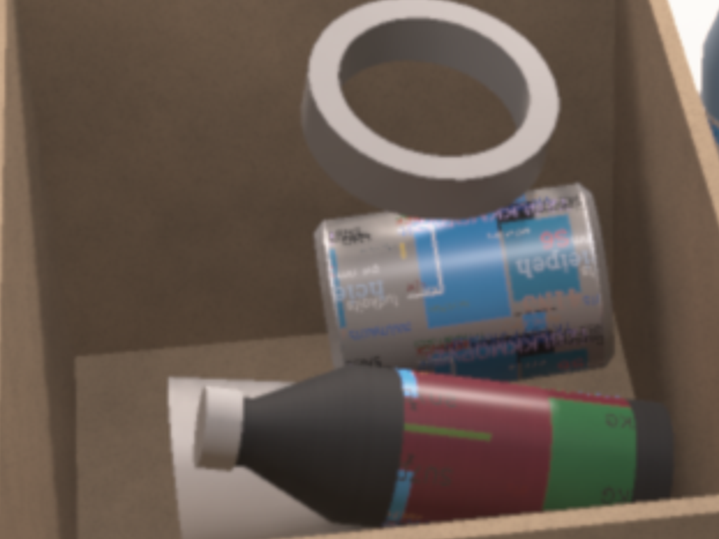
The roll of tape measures 3.7 inches across.
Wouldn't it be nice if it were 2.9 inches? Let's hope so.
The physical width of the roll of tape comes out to 3.7 inches.
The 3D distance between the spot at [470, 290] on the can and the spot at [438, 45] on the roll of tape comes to 4.5 inches.
